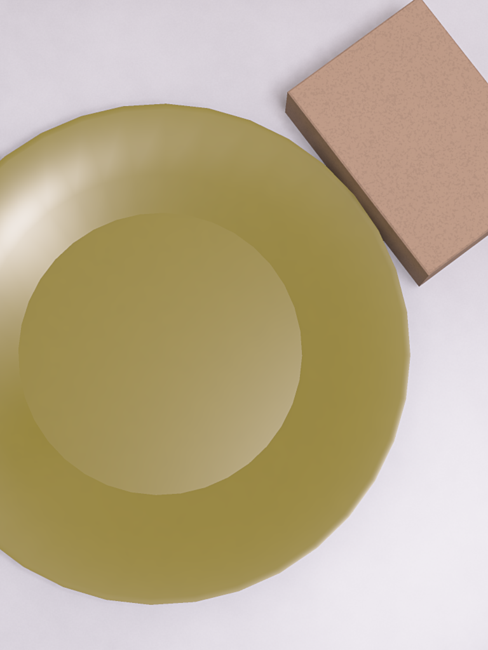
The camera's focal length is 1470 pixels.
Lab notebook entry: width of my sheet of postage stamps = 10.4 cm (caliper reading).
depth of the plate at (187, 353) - 71.1 cm
